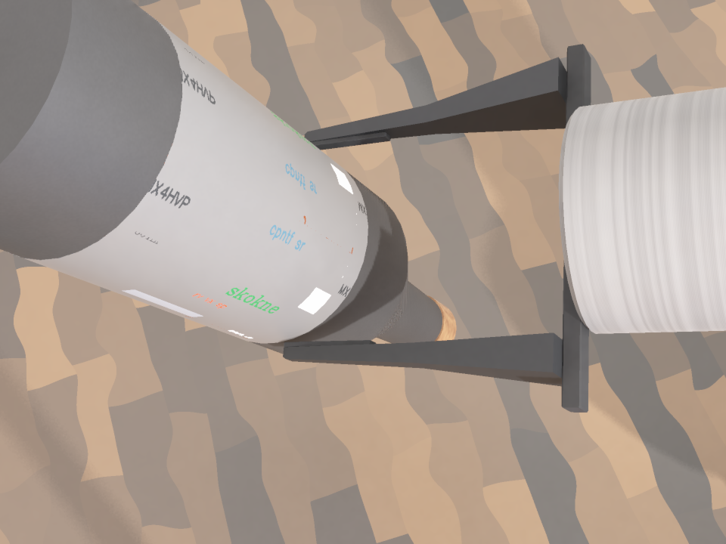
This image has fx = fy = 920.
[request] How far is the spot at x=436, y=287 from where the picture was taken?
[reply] around 602mm
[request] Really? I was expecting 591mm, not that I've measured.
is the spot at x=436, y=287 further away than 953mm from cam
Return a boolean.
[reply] false
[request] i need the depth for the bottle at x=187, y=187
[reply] around 244mm
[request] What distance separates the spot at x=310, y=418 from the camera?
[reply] around 556mm
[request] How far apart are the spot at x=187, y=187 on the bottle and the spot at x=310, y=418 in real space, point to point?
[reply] around 332mm
